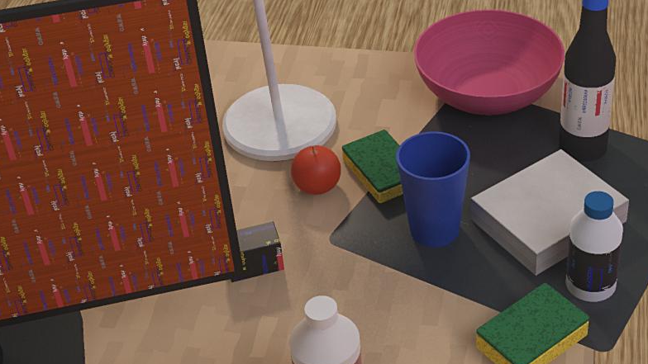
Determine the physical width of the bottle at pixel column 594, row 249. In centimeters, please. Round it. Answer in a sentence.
The bottle at pixel column 594, row 249 has a width of 5 centimetres.

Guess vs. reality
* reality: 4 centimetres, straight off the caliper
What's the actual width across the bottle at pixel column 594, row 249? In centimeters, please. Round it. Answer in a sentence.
Edge to edge, the bottle at pixel column 594, row 249 spans 4 centimetres.

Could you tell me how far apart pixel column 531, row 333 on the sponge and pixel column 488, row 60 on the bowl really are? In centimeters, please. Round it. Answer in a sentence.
In the real scene, pixel column 531, row 333 on the sponge and pixel column 488, row 60 on the bowl are separated by 38 centimetres, point to point.

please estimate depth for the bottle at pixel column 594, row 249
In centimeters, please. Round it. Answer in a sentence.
In camera coordinates, the bottle at pixel column 594, row 249 has a depth of 91 centimetres.

